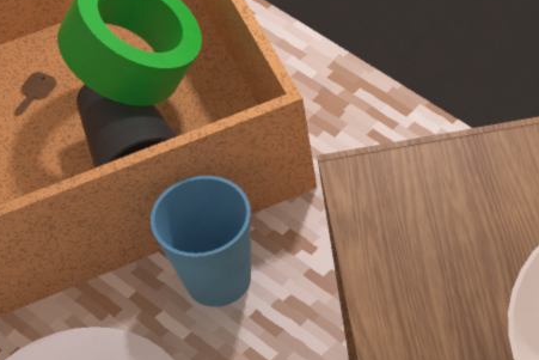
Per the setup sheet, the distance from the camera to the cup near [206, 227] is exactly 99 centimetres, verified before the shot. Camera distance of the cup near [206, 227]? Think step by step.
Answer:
Depth = 99.0 cm (from the question)
So the depth is 99.0 cm.
